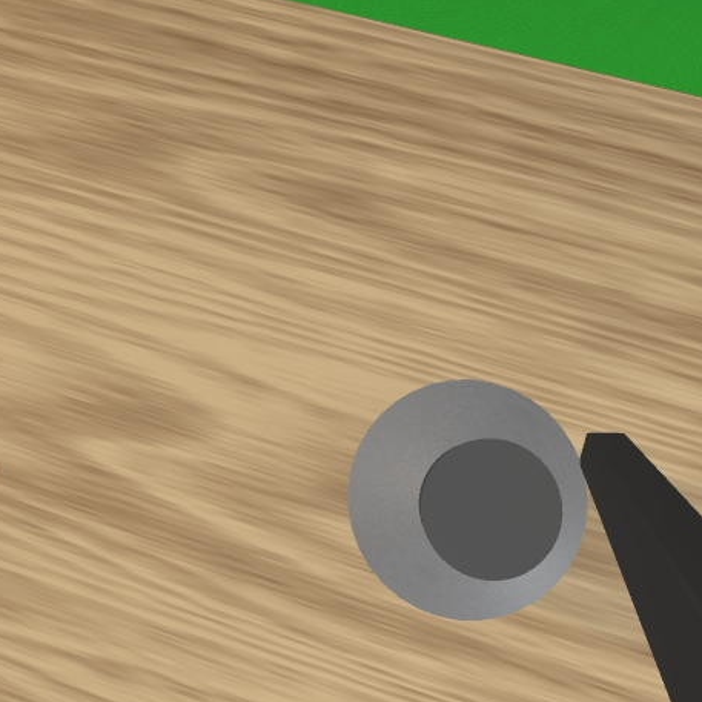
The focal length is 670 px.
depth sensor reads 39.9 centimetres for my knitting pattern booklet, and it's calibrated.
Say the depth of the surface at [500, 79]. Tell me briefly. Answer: Roughly 34.6 centimetres.
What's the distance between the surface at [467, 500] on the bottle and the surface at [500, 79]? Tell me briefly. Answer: Estimated: 27 centimetres.
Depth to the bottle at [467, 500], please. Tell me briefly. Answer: Depth: 14.2 centimetres.
